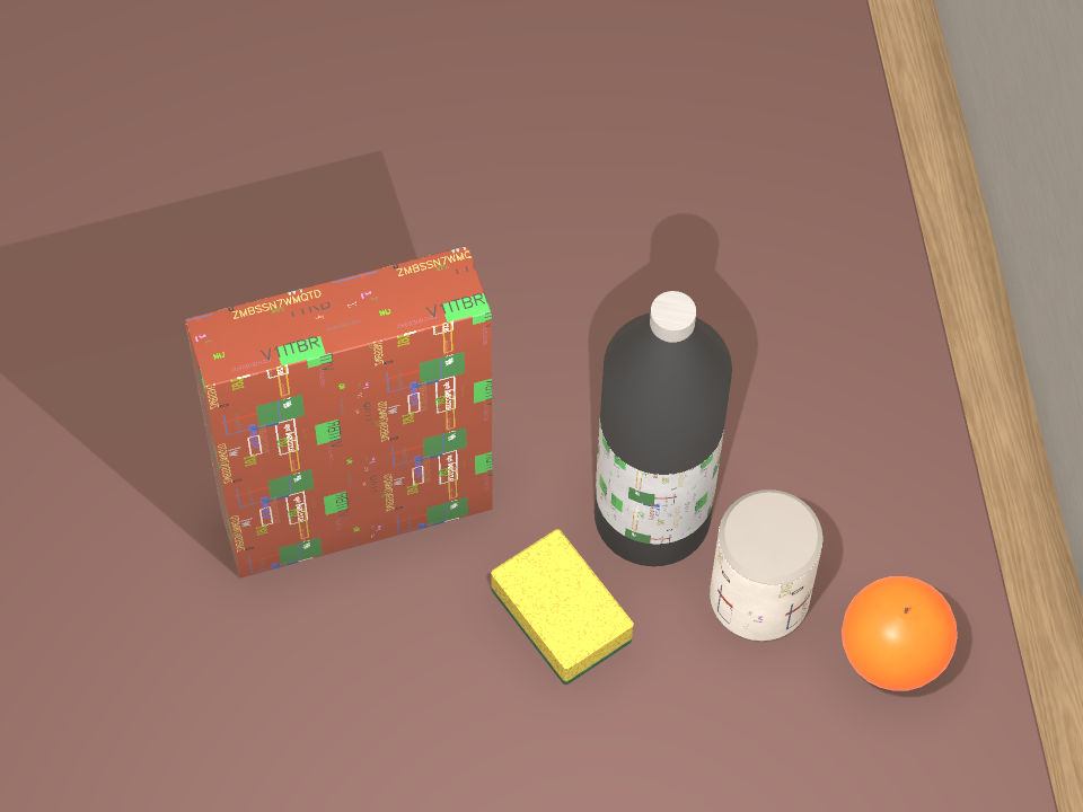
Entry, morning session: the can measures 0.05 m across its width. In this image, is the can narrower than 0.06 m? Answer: yep
